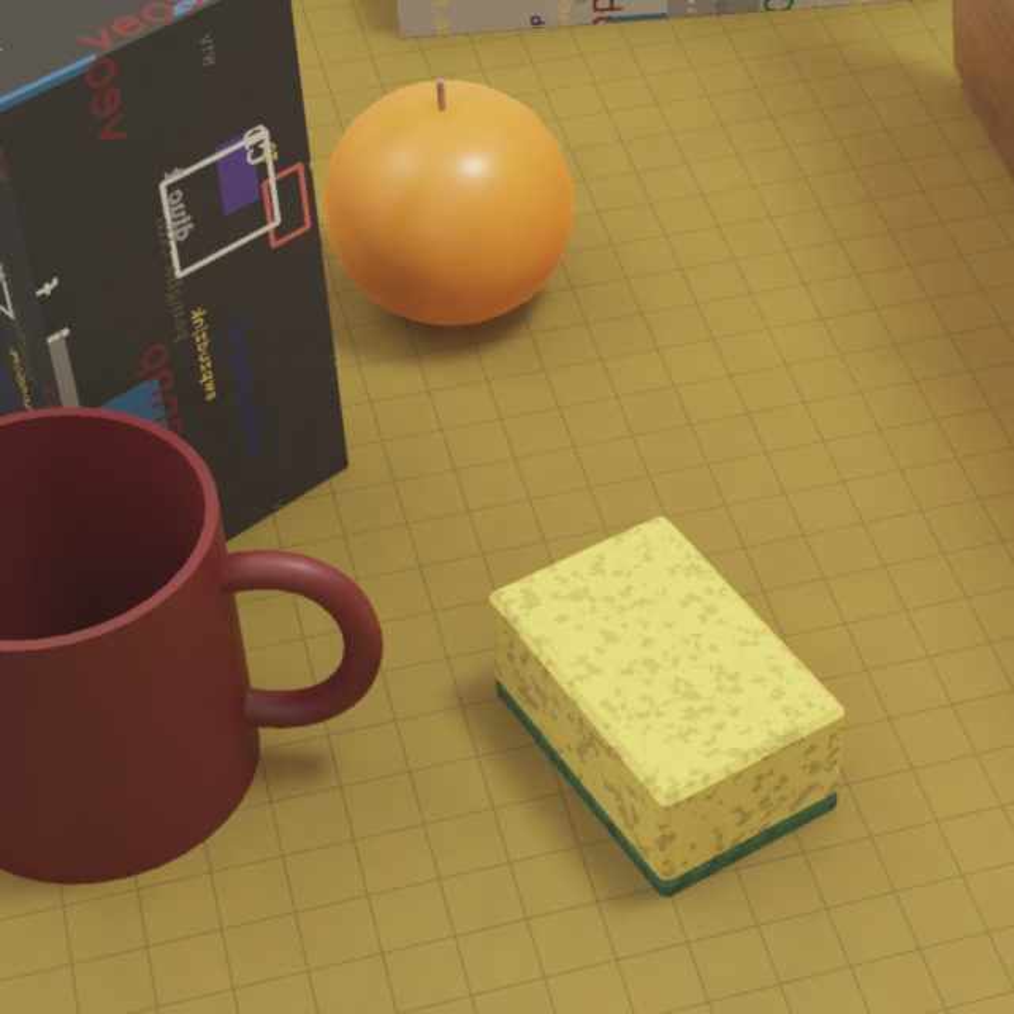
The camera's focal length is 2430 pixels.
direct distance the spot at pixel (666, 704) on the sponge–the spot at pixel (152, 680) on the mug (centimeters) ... 12.6
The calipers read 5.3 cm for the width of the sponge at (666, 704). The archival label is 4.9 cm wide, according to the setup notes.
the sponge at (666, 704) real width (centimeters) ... 5.3
